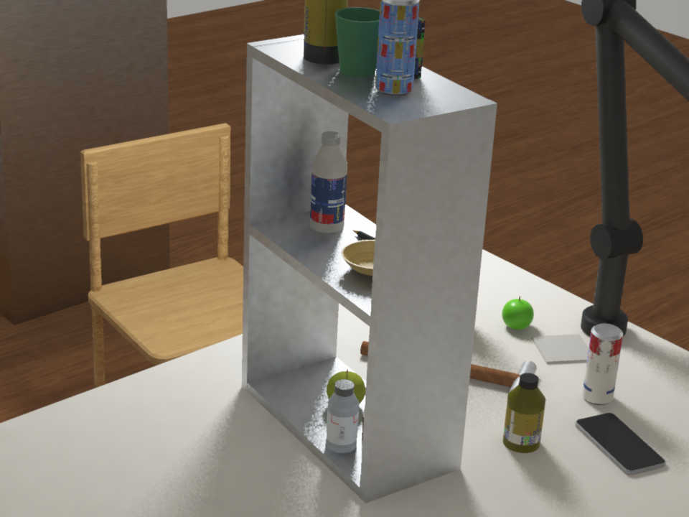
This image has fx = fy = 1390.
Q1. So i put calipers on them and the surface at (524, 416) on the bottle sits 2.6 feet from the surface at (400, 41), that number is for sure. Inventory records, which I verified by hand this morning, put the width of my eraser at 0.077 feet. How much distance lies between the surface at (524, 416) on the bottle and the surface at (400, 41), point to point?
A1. The stated value is 2.6 feet.

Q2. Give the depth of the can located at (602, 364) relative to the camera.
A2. It's 9.2 feet away.

